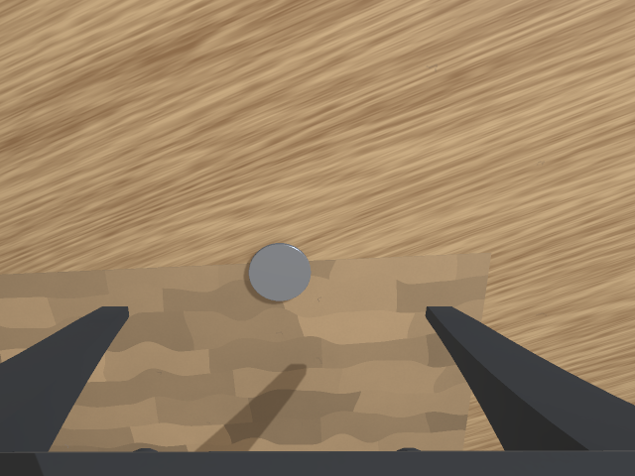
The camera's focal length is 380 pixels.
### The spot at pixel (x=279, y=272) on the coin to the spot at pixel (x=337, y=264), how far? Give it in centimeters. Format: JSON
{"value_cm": 2.4}

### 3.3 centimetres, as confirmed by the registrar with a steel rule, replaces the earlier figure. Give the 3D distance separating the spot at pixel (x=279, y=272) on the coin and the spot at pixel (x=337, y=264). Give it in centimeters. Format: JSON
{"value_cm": 3.3}

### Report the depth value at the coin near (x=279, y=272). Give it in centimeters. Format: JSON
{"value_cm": 20.8}

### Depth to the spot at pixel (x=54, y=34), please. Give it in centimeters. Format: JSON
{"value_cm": 16.3}

